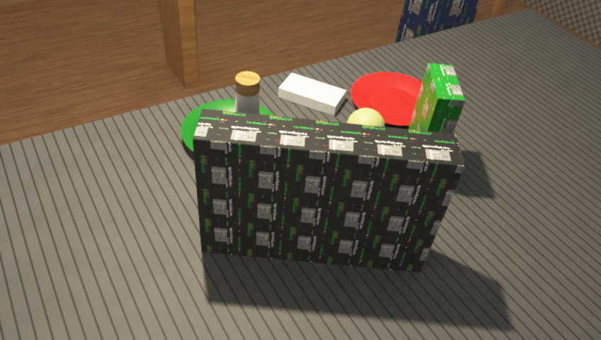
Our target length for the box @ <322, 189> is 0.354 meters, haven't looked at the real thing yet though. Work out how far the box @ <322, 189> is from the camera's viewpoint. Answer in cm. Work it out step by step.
Physical size ≈ 30.7 cm
Edge pixels: (196, 179), (448, 204)
Size in pixels = √((448 − 196)² + (204 − 179)²) = 253 px
Focal length ≈ 520 px
Distance from the camera = focal length × physical size / size in pixels = 520 × 30.7 / 253 = 63.1 cm
